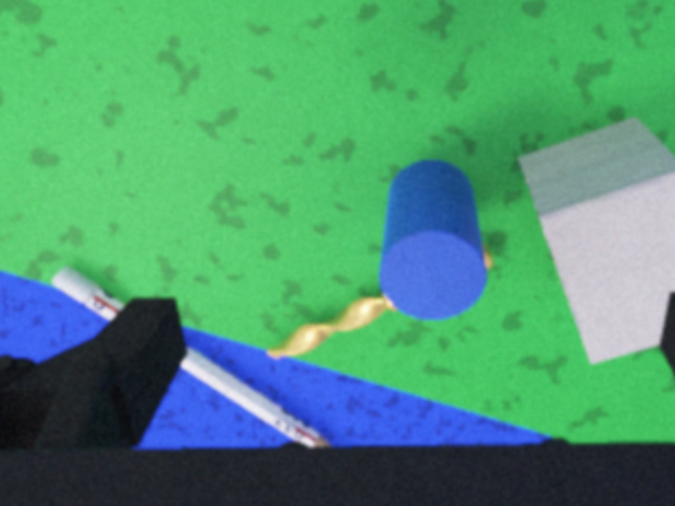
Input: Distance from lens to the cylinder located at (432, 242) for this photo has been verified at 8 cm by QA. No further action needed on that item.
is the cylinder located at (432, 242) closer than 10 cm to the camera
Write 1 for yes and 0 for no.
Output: 1
